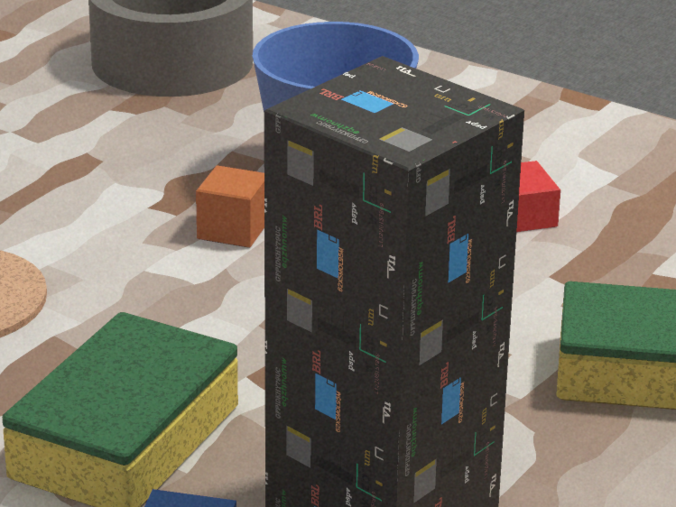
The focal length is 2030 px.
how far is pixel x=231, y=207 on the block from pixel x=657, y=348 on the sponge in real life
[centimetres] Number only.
24.5

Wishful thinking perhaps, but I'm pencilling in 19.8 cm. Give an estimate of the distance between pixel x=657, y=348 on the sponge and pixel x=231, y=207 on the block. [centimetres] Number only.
24.5

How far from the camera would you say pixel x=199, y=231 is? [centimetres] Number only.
105.5

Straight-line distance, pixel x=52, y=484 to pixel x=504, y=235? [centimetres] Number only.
22.7

